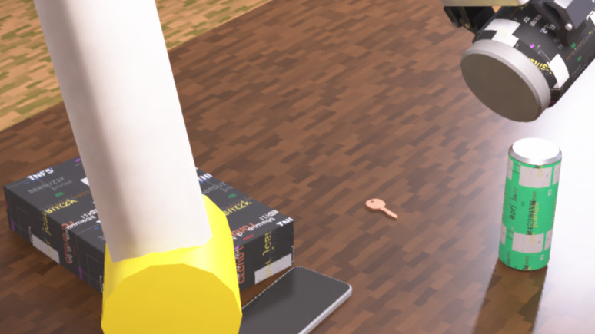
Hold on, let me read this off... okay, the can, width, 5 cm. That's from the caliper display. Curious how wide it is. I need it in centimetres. No need to estimate: it's 5 cm.
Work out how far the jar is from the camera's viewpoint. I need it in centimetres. Depth: 81.2 cm.
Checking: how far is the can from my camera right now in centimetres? It's 115.1 cm away.
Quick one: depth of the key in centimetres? The camera is 130.7 cm from the key.
